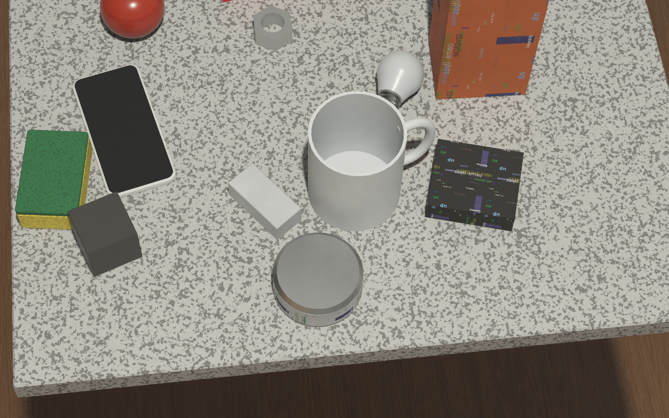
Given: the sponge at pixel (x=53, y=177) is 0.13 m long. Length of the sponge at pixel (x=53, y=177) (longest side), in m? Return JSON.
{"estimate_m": 0.13}
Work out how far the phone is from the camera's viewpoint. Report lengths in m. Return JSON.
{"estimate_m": 1.9}
